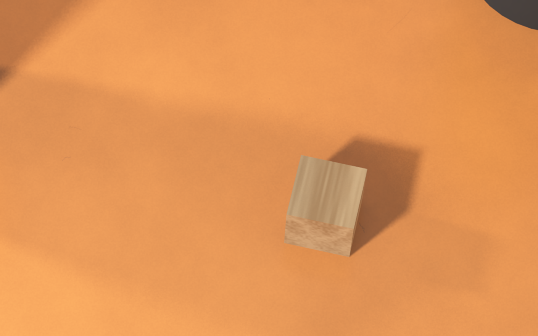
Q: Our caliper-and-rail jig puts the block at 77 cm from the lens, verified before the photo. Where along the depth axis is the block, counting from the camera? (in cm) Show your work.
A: Distance: about 77.0 cm (from the question)
Answer: 77.0 cm
